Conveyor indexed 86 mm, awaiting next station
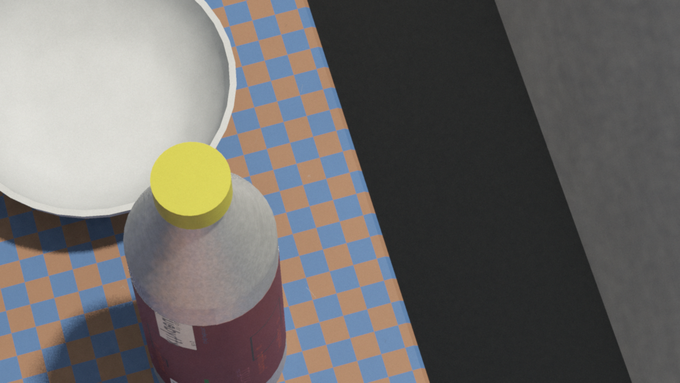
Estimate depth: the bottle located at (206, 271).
The bottle located at (206, 271) sits about 858 mm away.
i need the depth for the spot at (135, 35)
About 1054 mm from the camera.
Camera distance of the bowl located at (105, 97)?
1047 mm.
